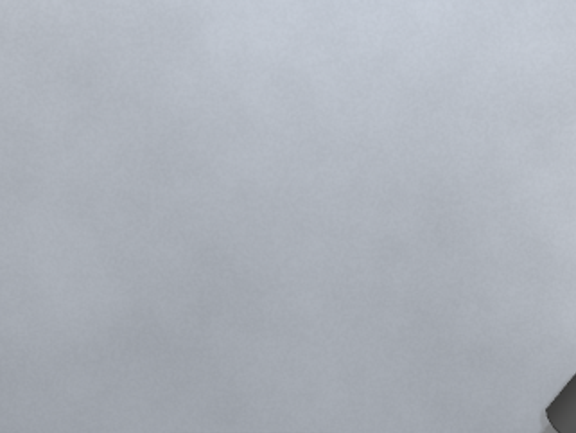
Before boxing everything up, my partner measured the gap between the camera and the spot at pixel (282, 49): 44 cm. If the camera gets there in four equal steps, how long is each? That comes to 11 cm.
